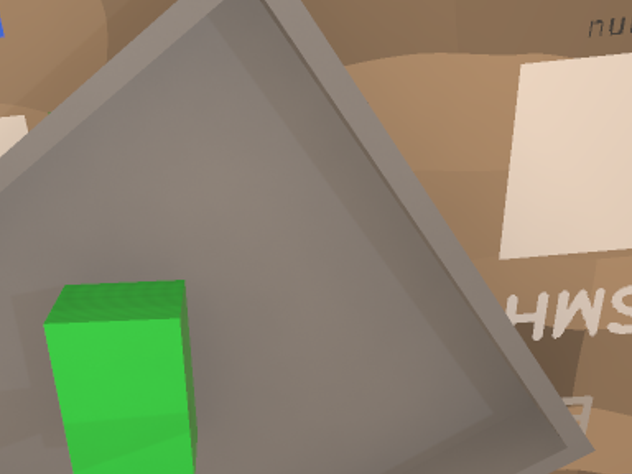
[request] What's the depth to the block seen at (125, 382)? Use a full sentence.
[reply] Seen from the camera, the block seen at (125, 382) lies at a depth of 6.8 inches.
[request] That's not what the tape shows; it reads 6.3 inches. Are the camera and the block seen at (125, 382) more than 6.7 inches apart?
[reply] No.
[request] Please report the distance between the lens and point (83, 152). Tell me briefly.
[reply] The depth at point (83, 152) is 6.3 inches.
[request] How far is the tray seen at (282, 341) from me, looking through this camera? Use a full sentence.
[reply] The distance from the camera to the tray seen at (282, 341) is 7.5 inches.
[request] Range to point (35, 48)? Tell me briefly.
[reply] The distance between the lens and point (35, 48) is 5.9 inches.
